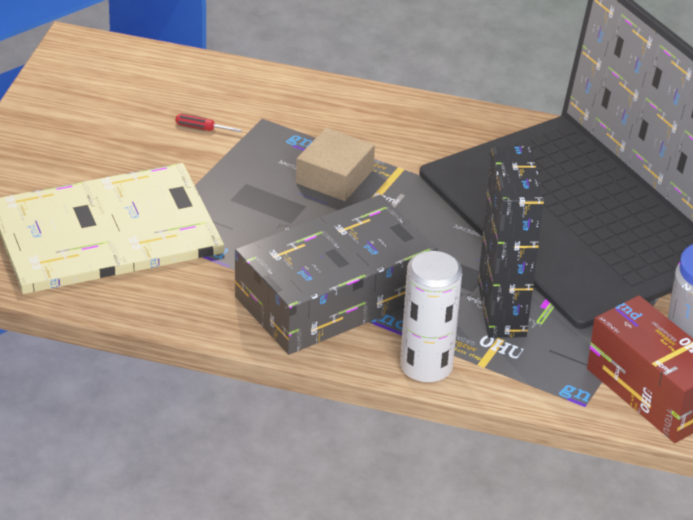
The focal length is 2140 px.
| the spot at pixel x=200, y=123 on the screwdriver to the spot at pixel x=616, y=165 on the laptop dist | 47 cm |
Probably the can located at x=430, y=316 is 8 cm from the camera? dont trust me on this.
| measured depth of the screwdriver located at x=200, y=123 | 244 cm |
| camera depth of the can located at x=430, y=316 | 208 cm |
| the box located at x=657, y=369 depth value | 206 cm |
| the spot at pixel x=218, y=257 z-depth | 228 cm |
